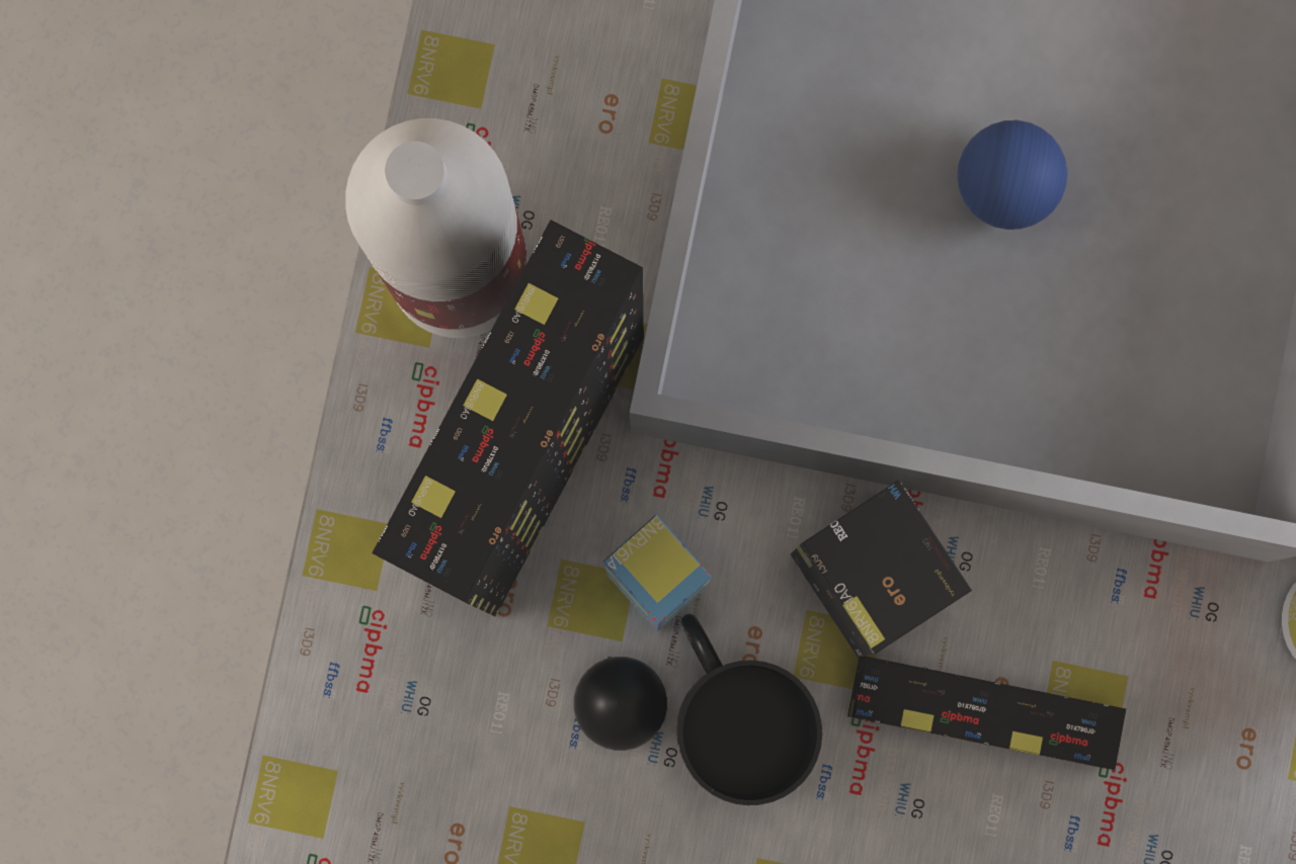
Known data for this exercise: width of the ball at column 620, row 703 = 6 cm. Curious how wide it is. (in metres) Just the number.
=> 0.06
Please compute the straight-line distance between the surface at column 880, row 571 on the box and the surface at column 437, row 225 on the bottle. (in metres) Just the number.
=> 0.36
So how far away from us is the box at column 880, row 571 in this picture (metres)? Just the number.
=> 1.62
